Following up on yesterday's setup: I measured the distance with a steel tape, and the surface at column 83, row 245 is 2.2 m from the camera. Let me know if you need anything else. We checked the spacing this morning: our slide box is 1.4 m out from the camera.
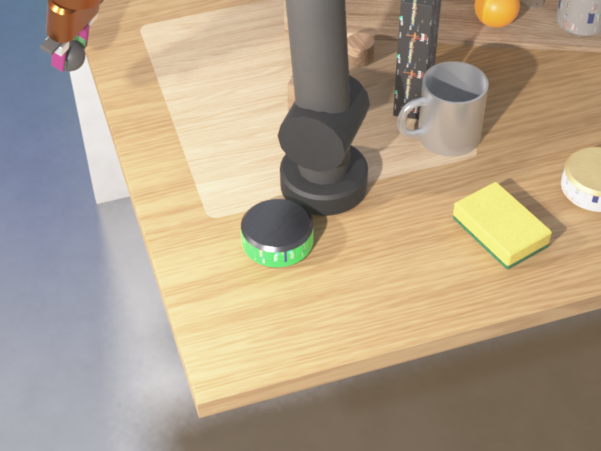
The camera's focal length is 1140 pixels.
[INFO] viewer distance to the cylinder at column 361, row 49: 1.6 m
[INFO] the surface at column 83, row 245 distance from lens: 2.2 m
